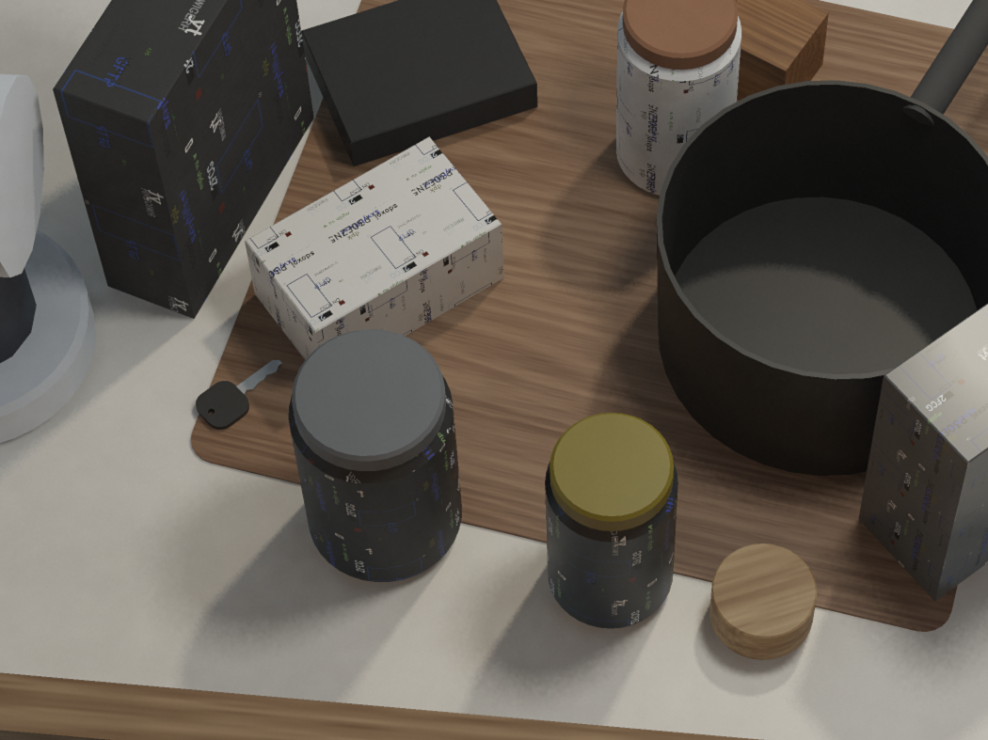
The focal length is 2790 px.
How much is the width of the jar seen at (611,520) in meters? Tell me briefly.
Close to 0.07 meters.
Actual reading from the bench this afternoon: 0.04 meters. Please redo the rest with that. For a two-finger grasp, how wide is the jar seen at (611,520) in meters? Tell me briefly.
It's 0.04 meters.
